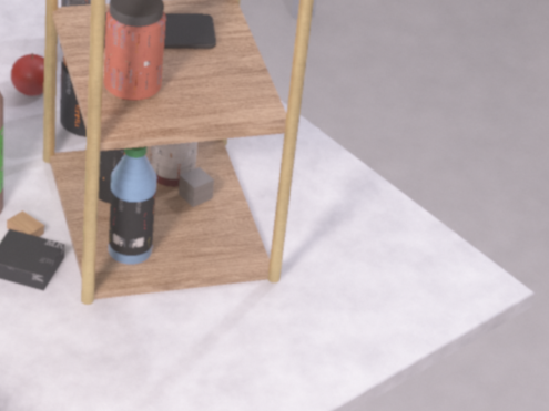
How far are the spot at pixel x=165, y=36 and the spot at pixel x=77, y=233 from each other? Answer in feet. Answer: 1
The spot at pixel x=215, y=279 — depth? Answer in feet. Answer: 8.5
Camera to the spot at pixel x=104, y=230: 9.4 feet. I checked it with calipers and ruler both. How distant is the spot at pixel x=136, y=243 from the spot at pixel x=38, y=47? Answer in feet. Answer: 2
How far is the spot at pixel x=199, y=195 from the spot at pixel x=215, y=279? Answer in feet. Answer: 0.6
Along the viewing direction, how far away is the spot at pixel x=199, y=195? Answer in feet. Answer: 9.6
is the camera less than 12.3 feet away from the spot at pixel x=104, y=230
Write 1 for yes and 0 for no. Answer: 1
